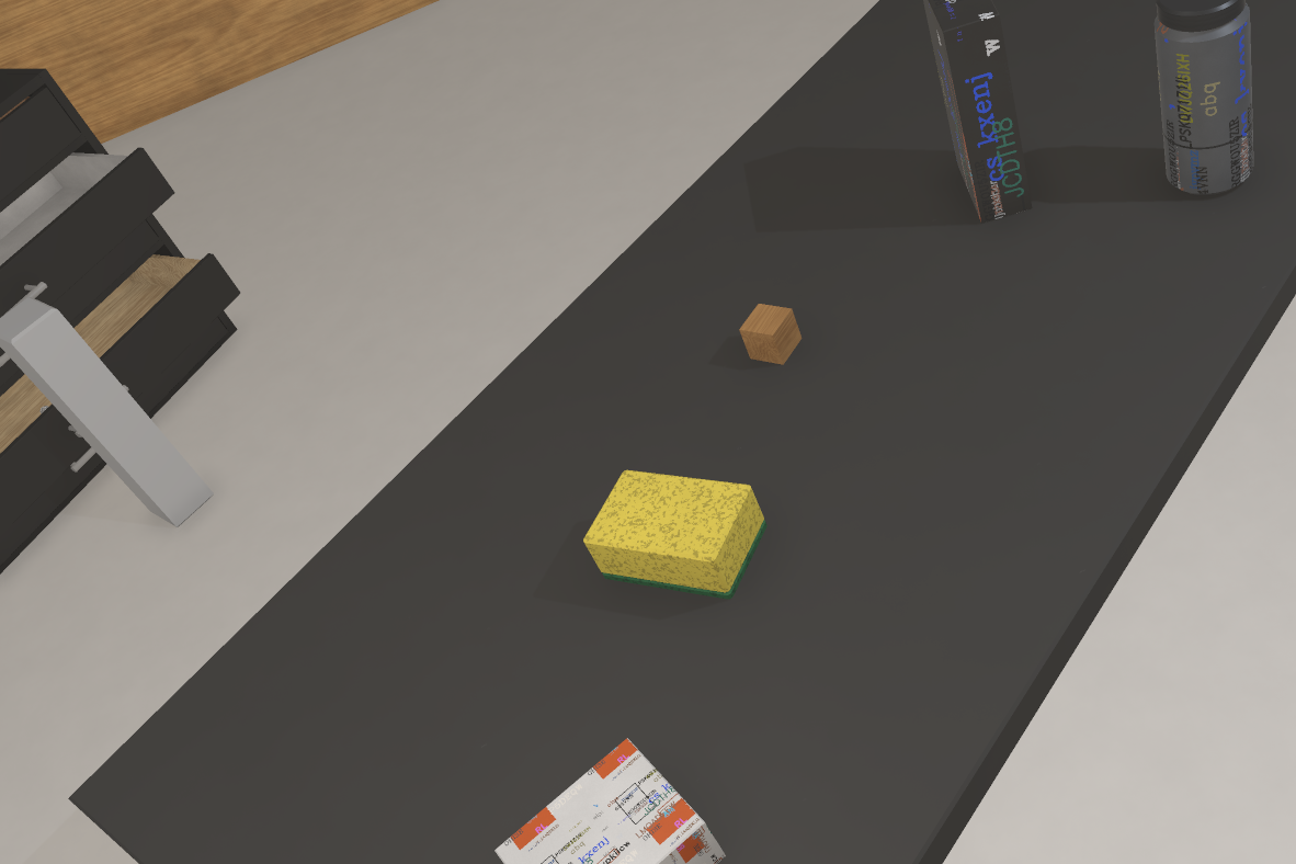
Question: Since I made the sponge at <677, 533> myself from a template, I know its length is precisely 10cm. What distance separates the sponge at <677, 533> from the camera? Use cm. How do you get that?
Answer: Actual size = 10.0 cm, as given
Endpoints: (596, 518), (757, 545)
Size in the image = sqrt((757 - 596)**2 + (545 - 518)**2) = 163 px
Focal length ~ 1310 px
Depth = focal length * actual size / size in the image = 1310 * 10.0 / 163 = 80.4 cm
